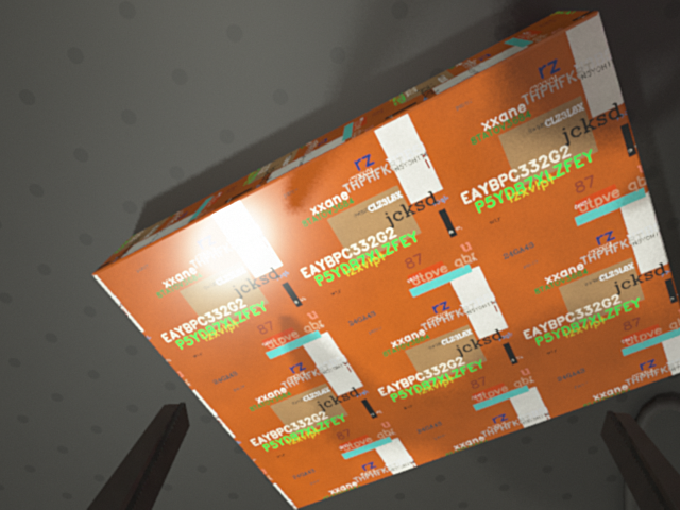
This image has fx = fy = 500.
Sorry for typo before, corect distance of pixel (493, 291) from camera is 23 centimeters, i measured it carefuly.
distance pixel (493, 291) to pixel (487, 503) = 21.2 centimeters
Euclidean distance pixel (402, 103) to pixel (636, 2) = 11.4 centimeters
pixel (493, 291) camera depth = 23 centimeters
